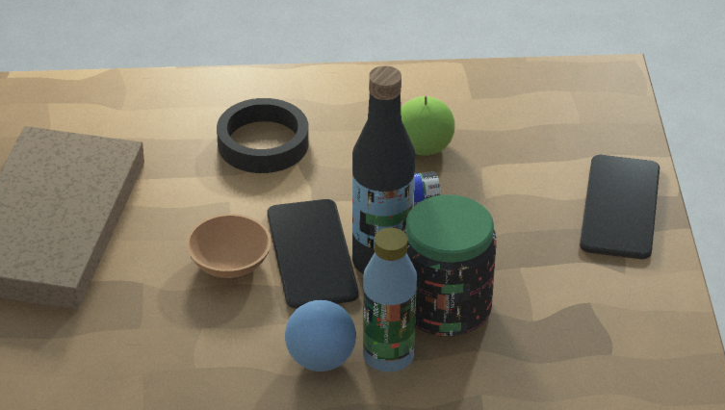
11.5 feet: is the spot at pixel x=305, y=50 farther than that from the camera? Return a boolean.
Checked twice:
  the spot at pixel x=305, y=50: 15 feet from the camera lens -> true
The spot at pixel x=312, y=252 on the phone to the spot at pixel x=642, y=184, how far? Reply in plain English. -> Straight line: 1.6 feet.
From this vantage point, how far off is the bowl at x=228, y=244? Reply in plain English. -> That's 8.6 feet.
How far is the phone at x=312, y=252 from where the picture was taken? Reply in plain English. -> 8.6 feet from the camera.
